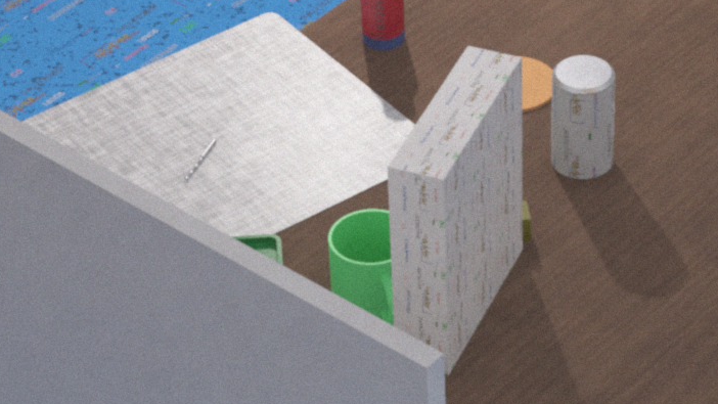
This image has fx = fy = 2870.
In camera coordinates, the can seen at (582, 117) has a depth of 2.99 m.
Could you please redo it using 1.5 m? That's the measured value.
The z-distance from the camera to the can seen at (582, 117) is 1.5 m.
